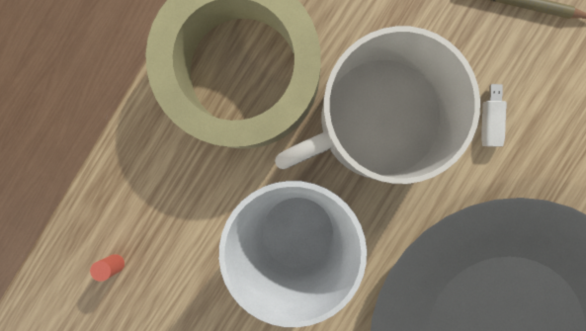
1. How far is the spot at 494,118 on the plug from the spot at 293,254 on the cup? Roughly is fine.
About 0.17 metres
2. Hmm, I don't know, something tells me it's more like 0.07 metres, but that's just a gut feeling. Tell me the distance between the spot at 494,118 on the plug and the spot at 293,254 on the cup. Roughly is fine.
About 0.17 metres
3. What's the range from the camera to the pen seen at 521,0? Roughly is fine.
About 0.36 metres
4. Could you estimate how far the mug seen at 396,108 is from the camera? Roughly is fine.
About 0.37 metres
